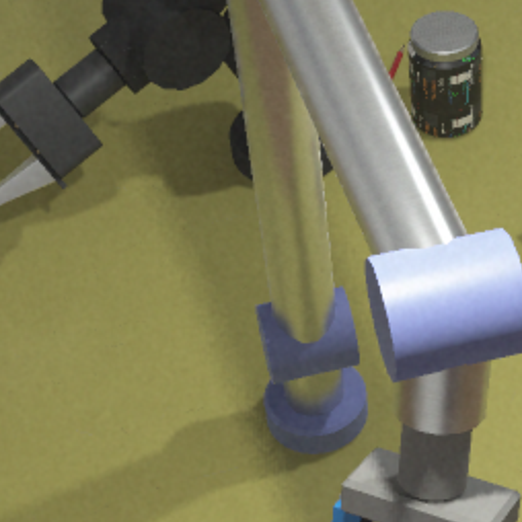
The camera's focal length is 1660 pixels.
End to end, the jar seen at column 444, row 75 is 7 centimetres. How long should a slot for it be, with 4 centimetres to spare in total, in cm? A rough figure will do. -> 11 centimetres.
